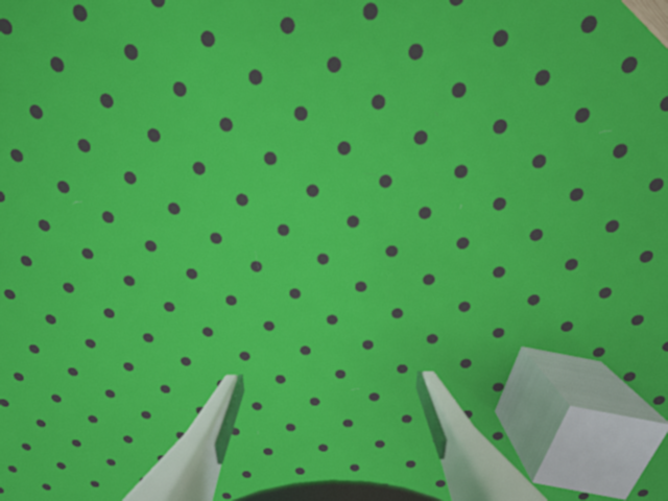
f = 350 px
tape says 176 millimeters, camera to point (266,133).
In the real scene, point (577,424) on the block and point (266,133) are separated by 203 millimeters, point to point.
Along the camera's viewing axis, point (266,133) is 176 millimeters out.
